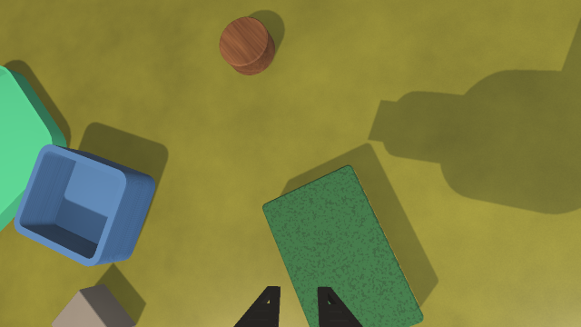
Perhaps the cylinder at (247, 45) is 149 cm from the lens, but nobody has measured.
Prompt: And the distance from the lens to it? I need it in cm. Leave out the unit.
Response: 28.1

